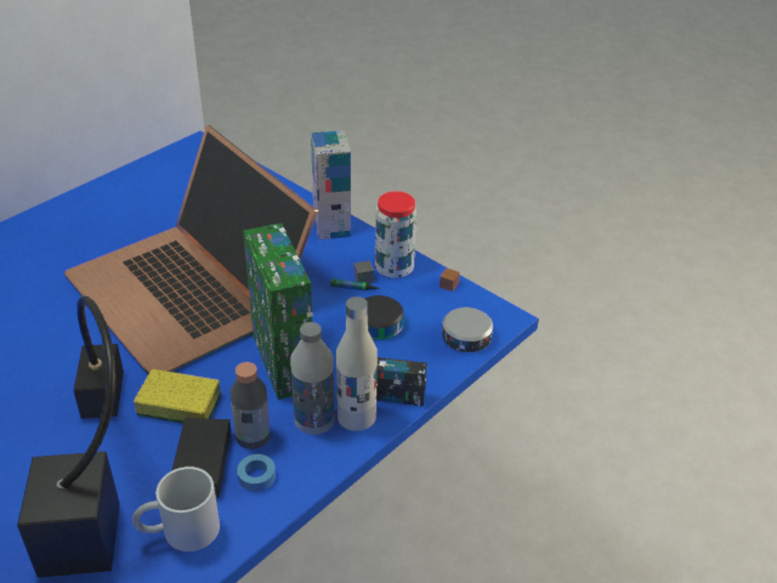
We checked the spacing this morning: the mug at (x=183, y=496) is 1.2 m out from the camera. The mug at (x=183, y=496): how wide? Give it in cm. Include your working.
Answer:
Distance ≈ 120.0 cm, as given
Endpoints: (156, 493), (219, 523)
Size in pixels = √((219 − 156)² + (523 − 493)²) = 70 px
Focal length ≈ 930 px
Actual size = distance × size in pixels / focal length = 120.0 × 70 / 930 = 9.0 cm
